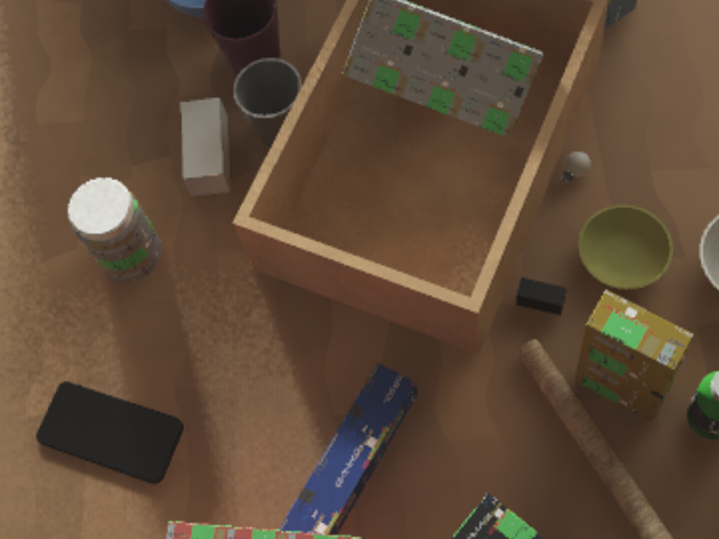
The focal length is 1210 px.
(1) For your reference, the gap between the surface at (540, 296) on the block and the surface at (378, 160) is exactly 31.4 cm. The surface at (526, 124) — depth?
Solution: 172.8 cm
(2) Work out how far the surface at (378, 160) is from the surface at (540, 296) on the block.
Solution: 31.4 cm
